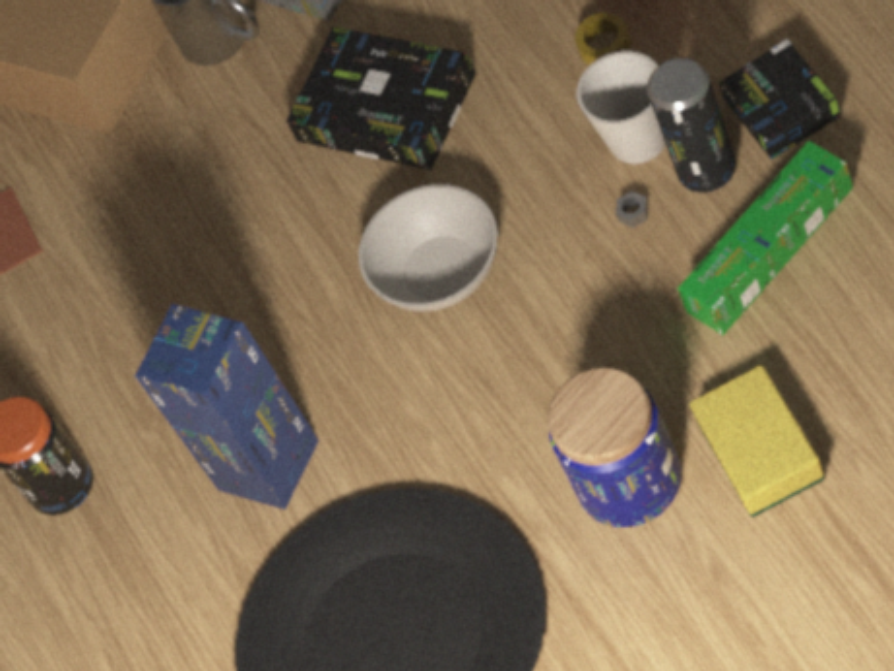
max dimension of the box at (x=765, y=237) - 0.18m.
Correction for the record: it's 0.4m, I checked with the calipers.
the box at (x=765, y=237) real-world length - 0.4m.
